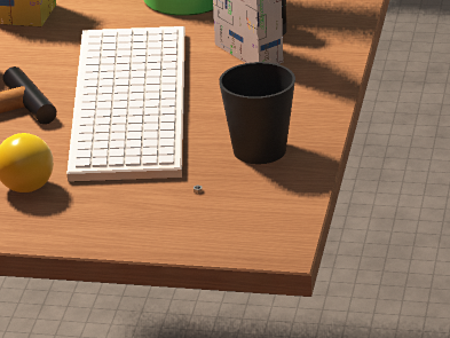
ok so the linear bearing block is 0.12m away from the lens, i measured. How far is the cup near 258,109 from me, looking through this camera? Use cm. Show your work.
True size ≈ 11.8 cm
Edges: (257, 62), (257, 163)
Size in the image = 163 − 62 = 101 px
Focal length ≈ 2240 px
Depth = focal length × true size / size in the image = 2240 × 11.8 / 101 = 261.7 cm
